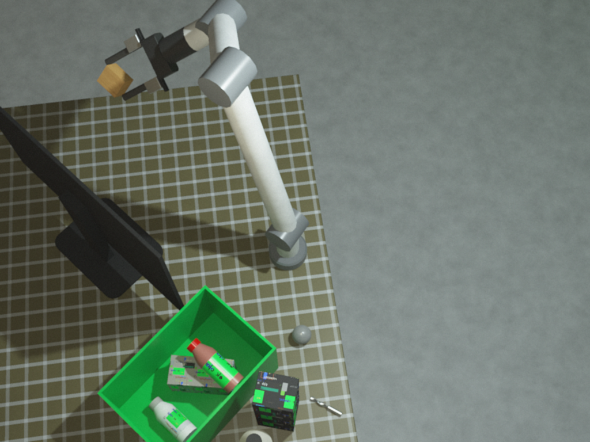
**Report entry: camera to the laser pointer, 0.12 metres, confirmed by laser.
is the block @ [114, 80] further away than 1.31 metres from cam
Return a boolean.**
True

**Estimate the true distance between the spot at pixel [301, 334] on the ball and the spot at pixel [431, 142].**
Roughly 1.51 metres

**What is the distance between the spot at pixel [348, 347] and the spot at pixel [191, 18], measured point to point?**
Roughly 1.54 metres

